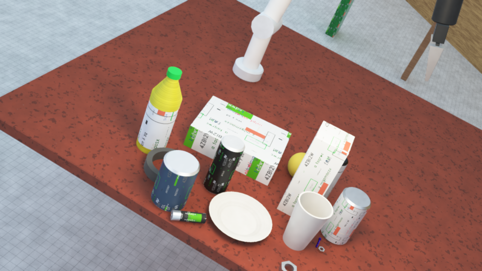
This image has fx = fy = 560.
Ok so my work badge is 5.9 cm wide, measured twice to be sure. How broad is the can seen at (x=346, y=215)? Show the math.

Depth ≈ 120.0 cm
Edges: (332, 207), (358, 224)
Apparent size = √((358 - 332)² + (224 - 207)²) = 31 px
Real size = depth · apparent size / focal length = 120.0 · 31 / 560 = 6.6 cm
